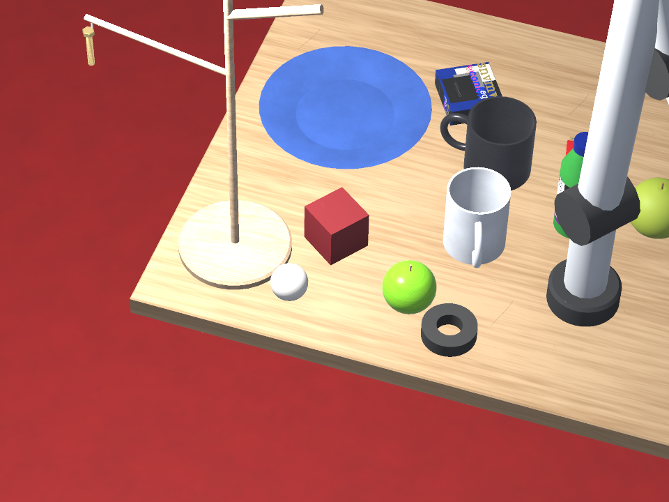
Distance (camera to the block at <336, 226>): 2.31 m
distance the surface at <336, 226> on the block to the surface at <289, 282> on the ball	0.08 m.
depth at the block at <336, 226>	2.31 m.
